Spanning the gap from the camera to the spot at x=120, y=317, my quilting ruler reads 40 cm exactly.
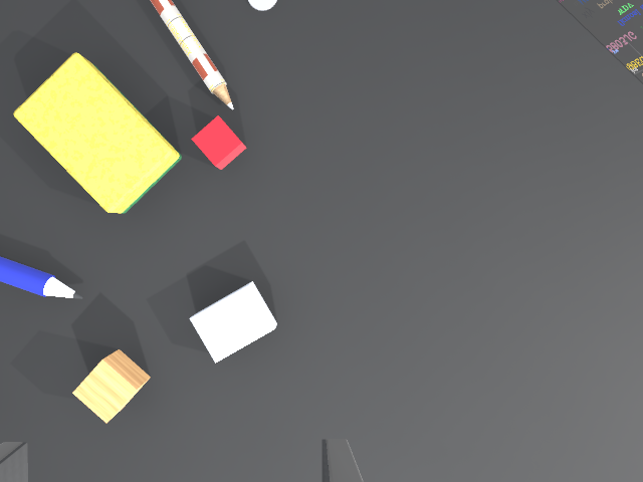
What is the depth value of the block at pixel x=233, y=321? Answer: Along the camera's viewing axis, the block at pixel x=233, y=321 is 37.9 cm out.
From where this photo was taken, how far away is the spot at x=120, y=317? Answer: Relative to the camera, the spot at x=120, y=317 sits at a depth of 40 cm.
